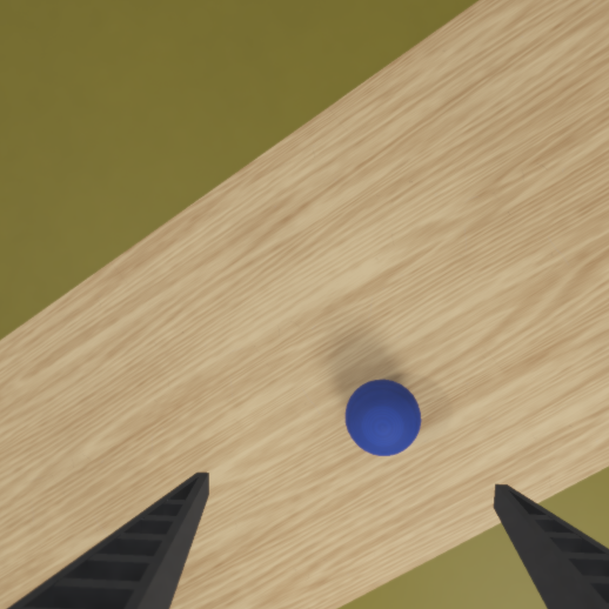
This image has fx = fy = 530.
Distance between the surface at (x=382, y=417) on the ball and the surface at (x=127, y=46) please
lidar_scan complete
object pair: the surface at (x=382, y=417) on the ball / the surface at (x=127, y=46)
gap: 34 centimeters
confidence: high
34 centimeters.
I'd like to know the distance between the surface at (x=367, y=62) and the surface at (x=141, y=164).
About 19 centimeters.
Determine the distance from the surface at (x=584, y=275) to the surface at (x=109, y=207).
About 36 centimeters.
